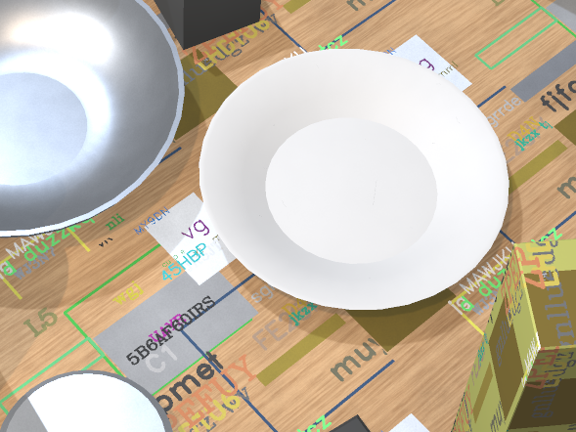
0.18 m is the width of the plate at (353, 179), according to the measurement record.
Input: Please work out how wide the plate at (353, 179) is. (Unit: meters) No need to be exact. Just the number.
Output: 0.18
